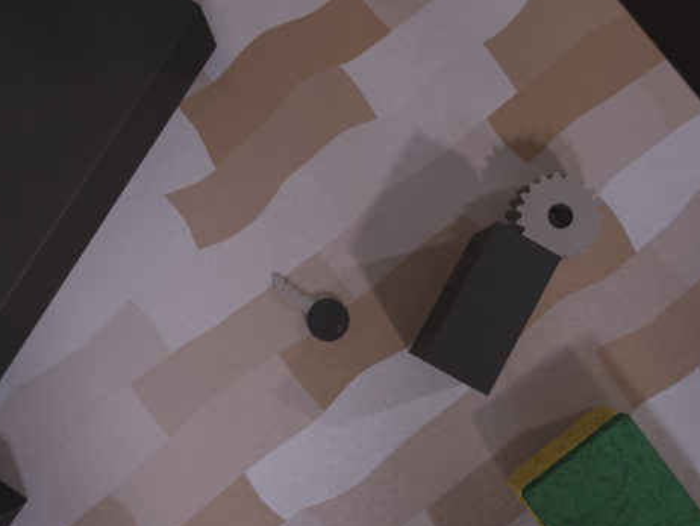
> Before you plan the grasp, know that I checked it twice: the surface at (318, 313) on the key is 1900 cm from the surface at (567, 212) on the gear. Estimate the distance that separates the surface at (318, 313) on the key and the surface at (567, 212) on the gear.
About 12.7 cm, going by the photo. Is 1900 cm a typo?
